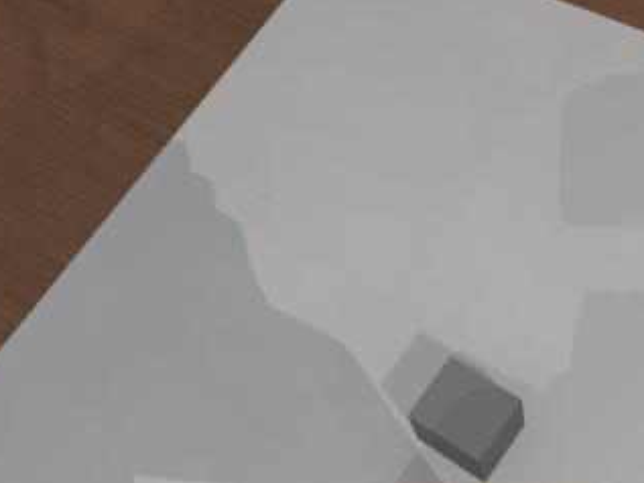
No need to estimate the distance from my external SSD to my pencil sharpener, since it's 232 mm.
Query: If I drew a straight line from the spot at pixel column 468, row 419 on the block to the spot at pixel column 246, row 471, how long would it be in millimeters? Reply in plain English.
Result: Somewhere around 84 mm.
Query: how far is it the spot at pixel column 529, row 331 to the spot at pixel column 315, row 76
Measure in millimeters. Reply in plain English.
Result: Straight line: 147 mm.
